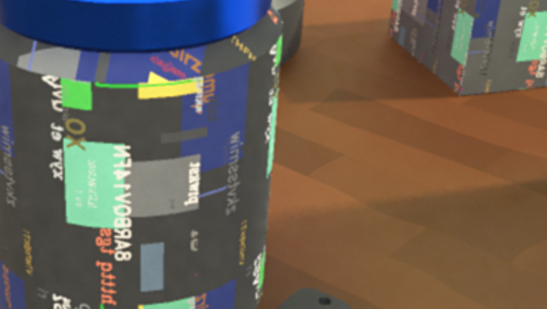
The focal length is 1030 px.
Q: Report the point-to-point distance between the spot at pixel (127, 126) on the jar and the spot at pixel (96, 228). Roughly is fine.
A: Approx. 3 cm
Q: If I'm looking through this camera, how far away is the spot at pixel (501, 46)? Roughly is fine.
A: Approx. 44 cm
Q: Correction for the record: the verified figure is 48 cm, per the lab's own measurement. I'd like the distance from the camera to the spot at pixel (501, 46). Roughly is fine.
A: 48 cm
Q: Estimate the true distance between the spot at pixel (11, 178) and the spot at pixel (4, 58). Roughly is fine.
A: Approx. 4 cm
